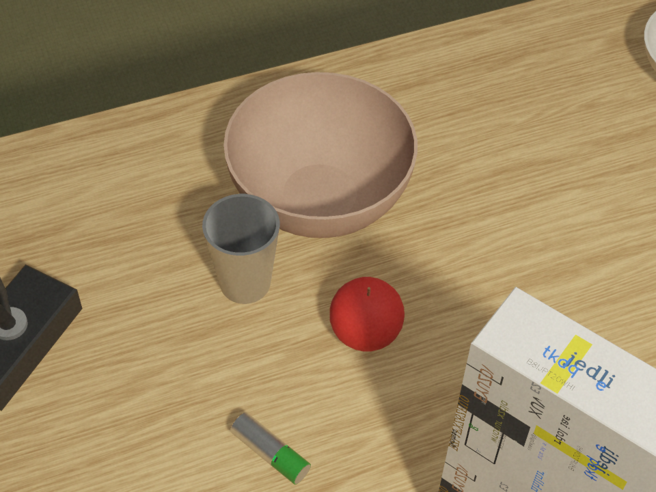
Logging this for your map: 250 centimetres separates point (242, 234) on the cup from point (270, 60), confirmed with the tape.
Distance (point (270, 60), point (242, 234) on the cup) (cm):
250
